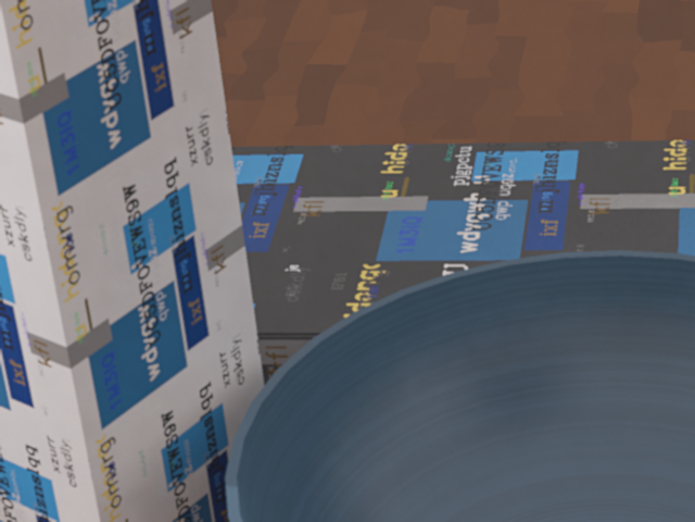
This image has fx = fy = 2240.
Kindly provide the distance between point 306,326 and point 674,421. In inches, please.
I'd say 5 inches.

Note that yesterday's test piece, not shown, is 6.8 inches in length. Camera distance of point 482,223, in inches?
29.9 inches, roughly.

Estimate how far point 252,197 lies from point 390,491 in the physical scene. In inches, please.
My estimate is 6.9 inches.

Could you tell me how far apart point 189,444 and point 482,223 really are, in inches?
They're about 7.1 inches apart.

